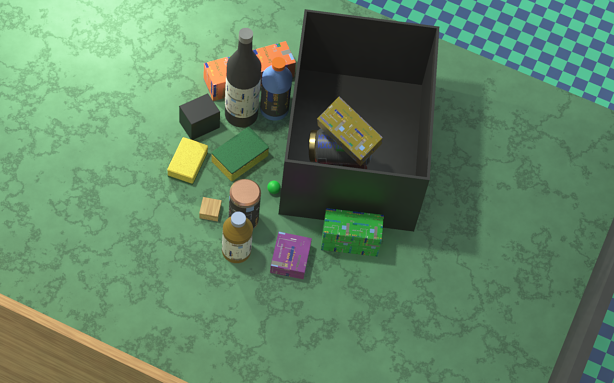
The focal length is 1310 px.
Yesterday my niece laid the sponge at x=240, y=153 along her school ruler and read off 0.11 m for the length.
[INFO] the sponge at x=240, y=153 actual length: 0.11 m.
